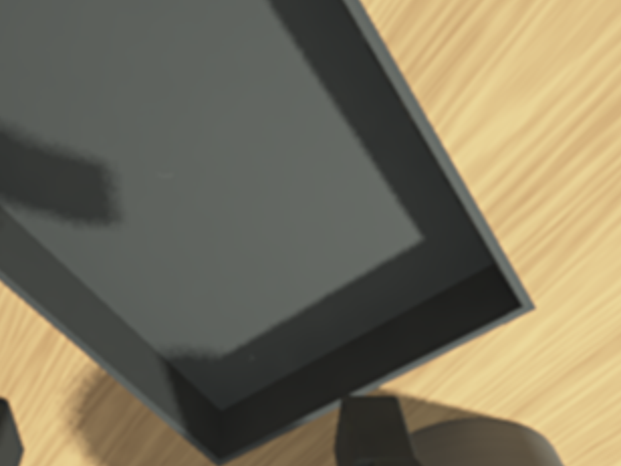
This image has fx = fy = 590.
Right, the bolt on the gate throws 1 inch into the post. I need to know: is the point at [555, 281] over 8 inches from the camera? No
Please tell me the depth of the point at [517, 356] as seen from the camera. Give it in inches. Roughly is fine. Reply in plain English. The depth is 7 inches.
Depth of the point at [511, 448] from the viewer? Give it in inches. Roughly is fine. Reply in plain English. I'd estimate 7 inches.
